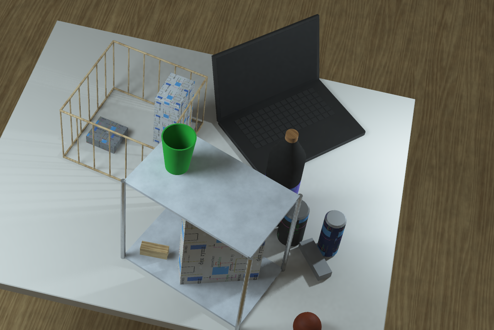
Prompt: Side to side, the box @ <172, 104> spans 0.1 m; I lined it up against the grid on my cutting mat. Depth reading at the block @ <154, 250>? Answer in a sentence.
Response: The block @ <154, 250> has a depth from the camera of 3.13 m.

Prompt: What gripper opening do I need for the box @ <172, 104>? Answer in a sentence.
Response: The width across the box @ <172, 104> works out to 0.1 m.

